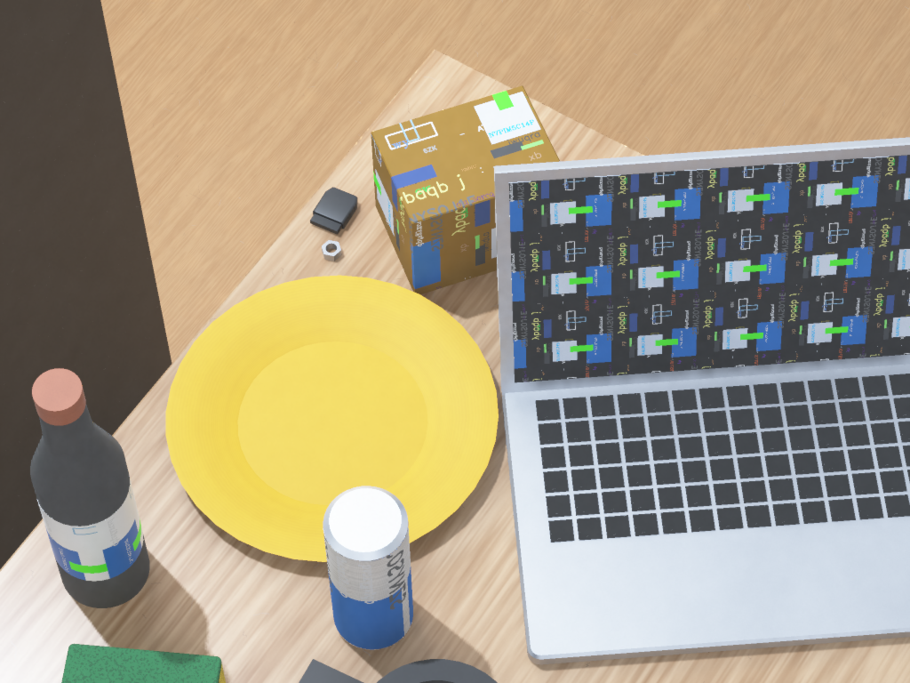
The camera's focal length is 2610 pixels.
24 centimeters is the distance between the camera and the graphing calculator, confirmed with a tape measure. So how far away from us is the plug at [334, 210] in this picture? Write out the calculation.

Actual size: about 2.6 cm
Edges: (318, 203), (350, 216)
Size in the image = sqrt((350 - 318)^2 + (216 - 203)^2) = 35 px
Distance from the camera = focal length * actual size / size in the image = 2610 * 2.6 / 35 = 193.9 cm
